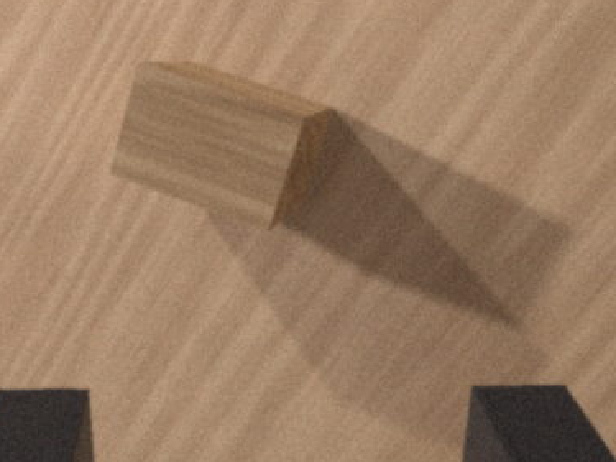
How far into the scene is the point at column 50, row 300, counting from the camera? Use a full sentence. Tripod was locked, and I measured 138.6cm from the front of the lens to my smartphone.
The point at column 50, row 300 has a depth from the camera of 45.9cm.
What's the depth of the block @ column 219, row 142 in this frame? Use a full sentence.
The range from the camera to the block @ column 219, row 142 is 35cm.
